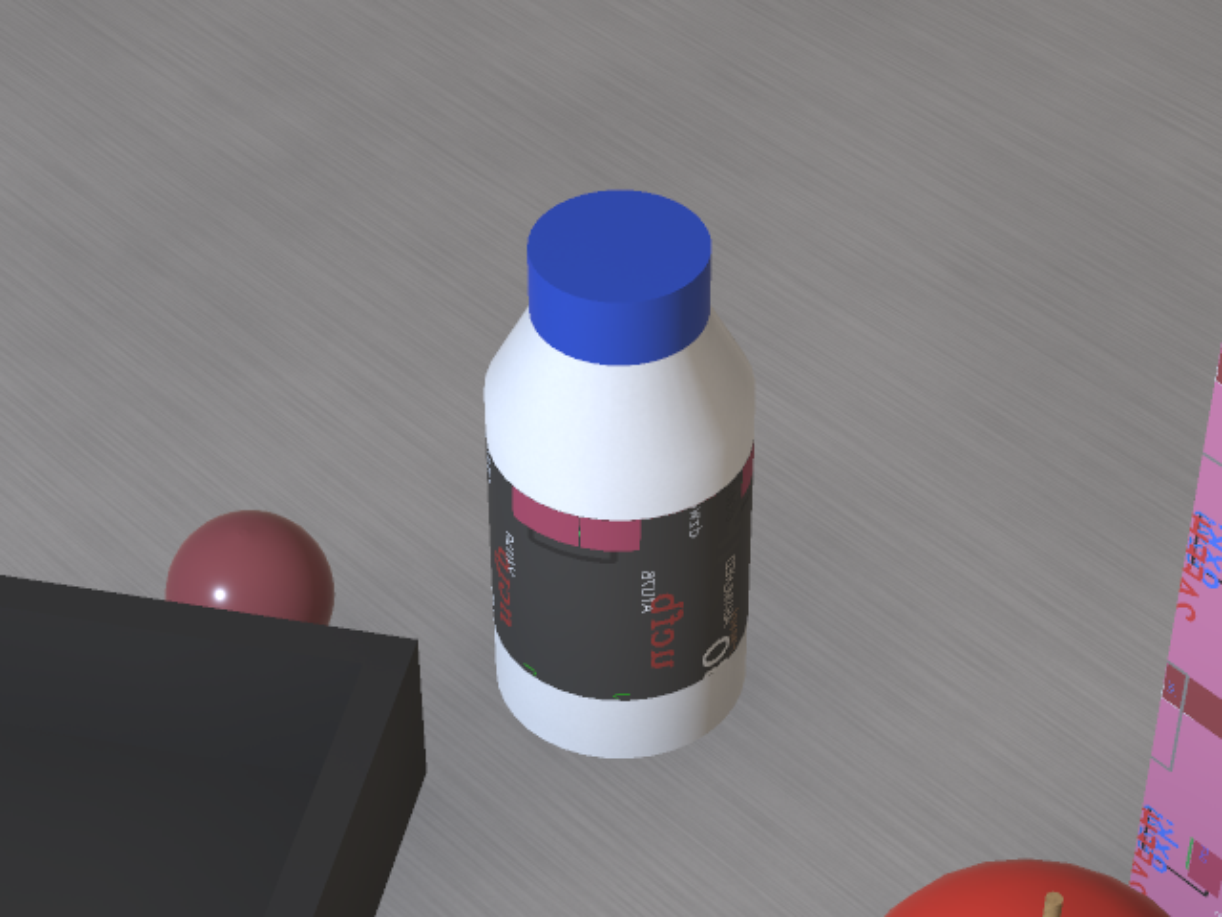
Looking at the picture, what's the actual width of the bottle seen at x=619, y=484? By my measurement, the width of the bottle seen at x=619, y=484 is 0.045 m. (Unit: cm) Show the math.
Physical span = 4.5 cm (your figure)
No estimate is needed, so the answer is 4.5 cm.
